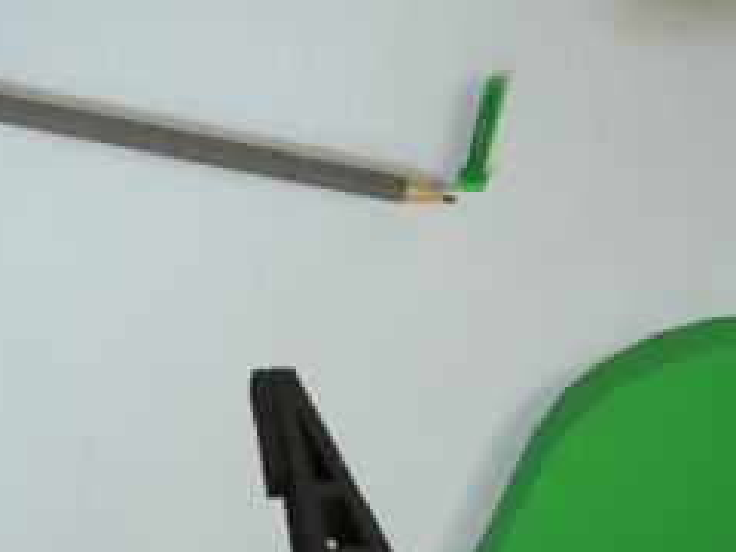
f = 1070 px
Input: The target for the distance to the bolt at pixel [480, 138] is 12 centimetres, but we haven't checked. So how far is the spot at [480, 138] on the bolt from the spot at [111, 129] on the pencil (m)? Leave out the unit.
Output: 0.081
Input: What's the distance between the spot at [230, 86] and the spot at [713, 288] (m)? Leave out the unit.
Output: 0.14
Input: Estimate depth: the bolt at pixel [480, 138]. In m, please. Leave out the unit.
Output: 0.244
